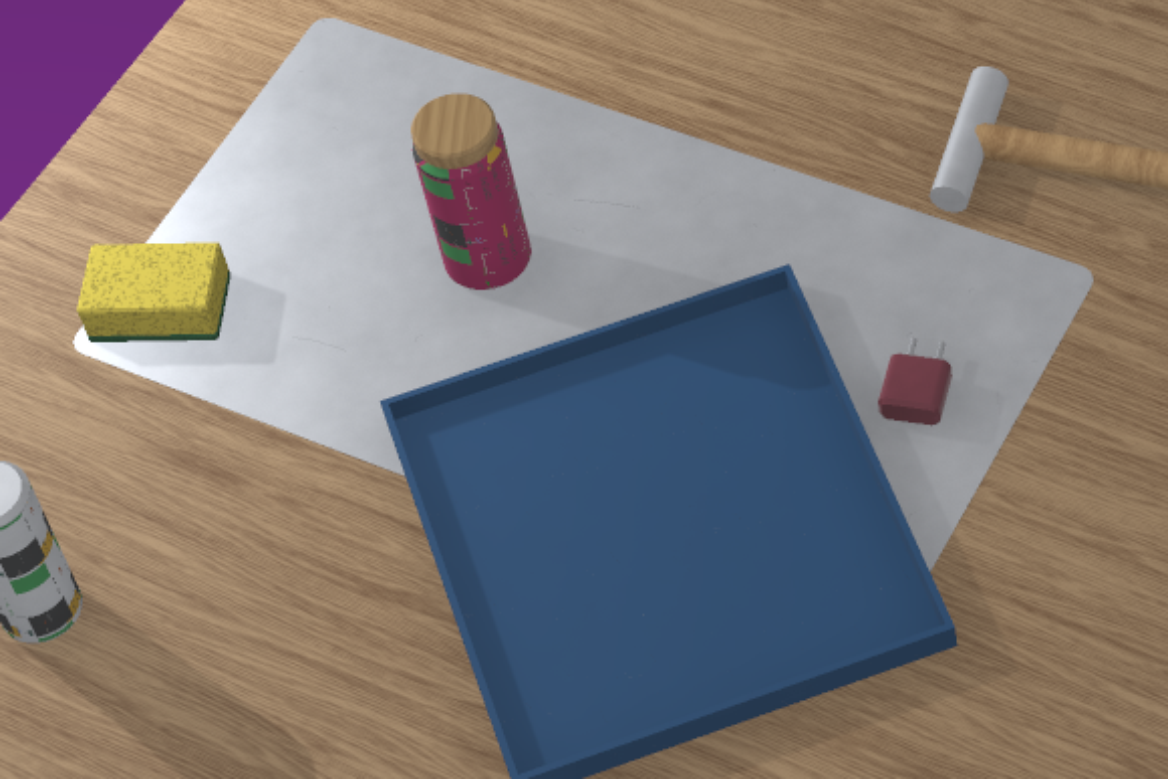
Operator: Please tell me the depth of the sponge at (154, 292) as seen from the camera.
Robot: 2.38 metres.
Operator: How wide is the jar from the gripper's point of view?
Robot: 0.06 metres.
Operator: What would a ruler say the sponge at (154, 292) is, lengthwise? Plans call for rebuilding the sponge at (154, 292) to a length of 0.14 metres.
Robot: 0.1 metres.
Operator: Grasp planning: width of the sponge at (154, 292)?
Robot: 0.07 metres.
